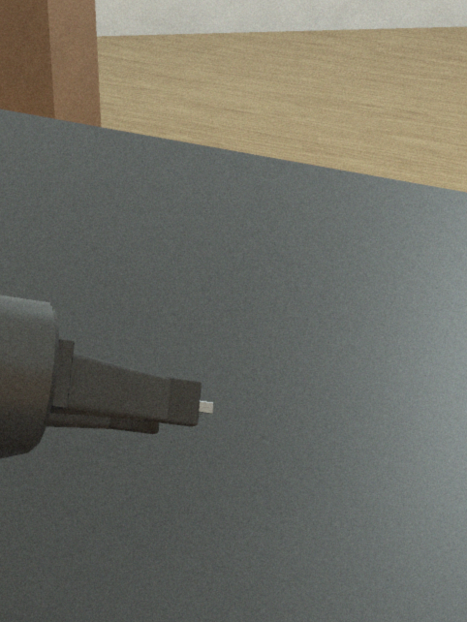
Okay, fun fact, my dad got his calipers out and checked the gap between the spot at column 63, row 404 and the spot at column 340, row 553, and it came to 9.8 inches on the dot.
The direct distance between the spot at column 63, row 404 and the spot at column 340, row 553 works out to 9.8 inches.
